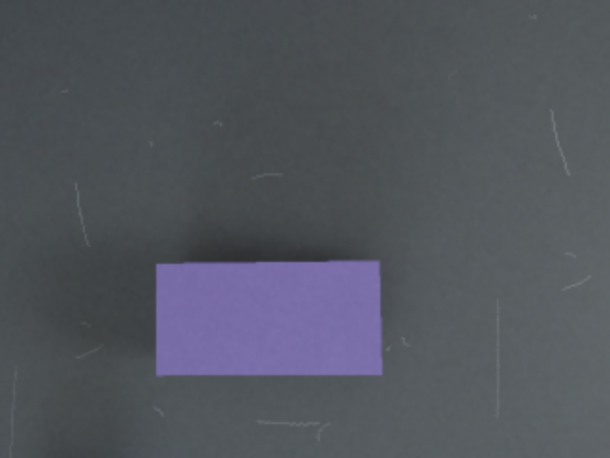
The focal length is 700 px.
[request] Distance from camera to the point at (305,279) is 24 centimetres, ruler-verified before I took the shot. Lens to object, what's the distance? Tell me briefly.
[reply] Using the given value, 24 centimetres.
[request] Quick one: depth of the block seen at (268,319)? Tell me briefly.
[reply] The depth is 24 centimetres.
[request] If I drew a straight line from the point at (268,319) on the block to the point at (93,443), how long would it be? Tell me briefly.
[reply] Straight line: 9.9 centimetres.
